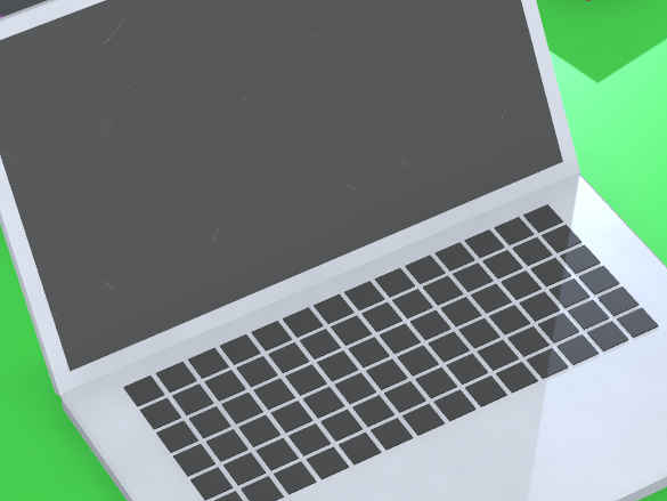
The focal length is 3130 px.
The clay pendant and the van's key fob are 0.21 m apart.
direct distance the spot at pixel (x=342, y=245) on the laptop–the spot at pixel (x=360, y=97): 0.08 m
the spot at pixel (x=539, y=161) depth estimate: 1.75 m
